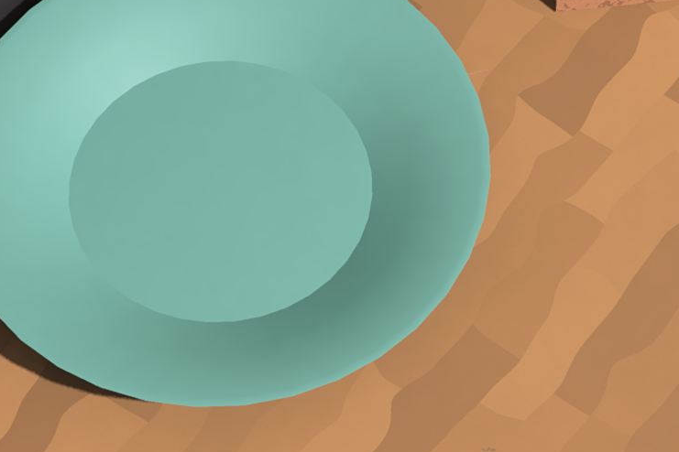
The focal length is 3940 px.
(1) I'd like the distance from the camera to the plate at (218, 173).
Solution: 47.8 in
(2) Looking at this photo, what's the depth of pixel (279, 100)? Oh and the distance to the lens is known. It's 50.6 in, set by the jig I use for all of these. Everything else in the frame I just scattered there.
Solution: 50.6 in
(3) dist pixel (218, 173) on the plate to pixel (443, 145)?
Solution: 2.9 in
